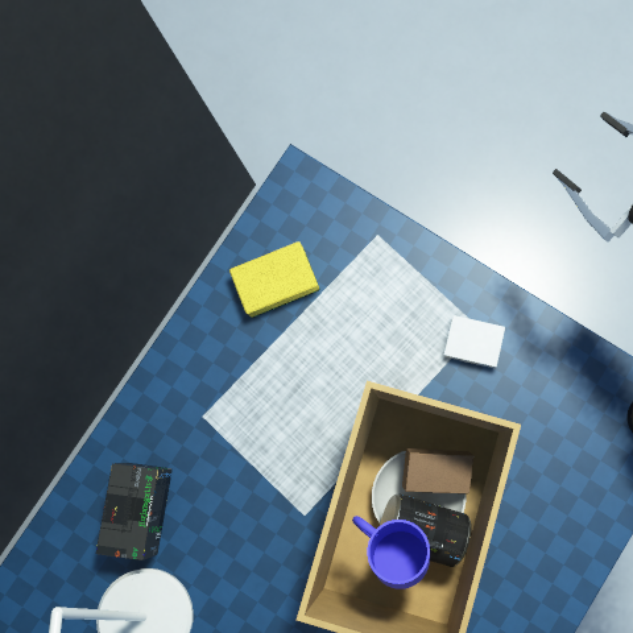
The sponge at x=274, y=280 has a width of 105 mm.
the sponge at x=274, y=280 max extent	149 mm
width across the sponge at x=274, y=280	105 mm
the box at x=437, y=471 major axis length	127 mm
